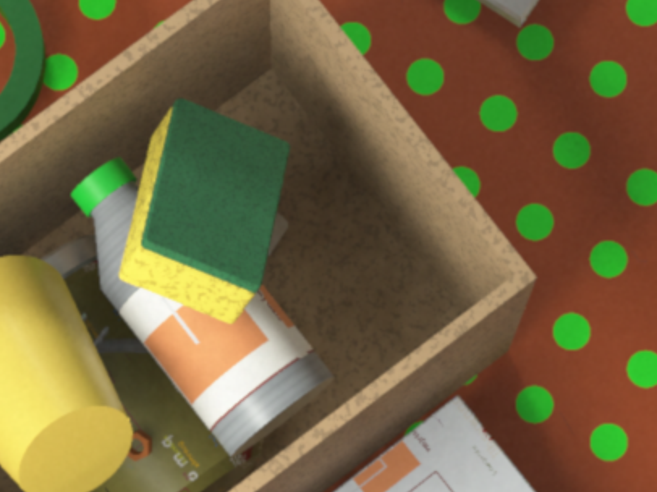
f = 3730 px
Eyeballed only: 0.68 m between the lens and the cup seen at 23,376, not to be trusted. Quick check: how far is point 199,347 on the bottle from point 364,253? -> Approx. 0.21 m.
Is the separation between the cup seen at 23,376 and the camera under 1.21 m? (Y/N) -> N.
